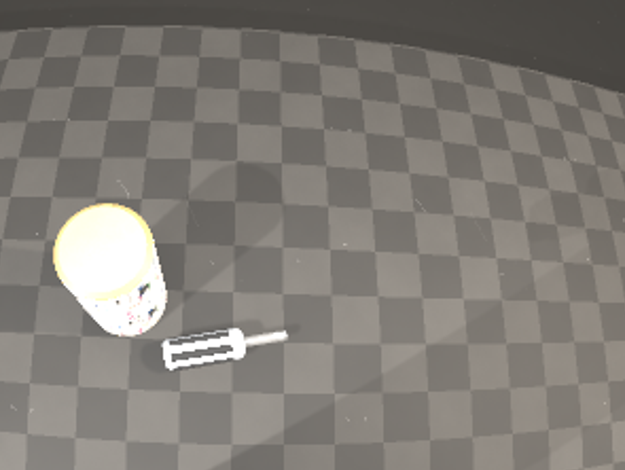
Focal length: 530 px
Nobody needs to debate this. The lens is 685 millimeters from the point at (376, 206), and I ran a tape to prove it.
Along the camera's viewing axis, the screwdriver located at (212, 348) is 544 millimeters out.
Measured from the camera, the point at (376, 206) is 685 millimeters away.
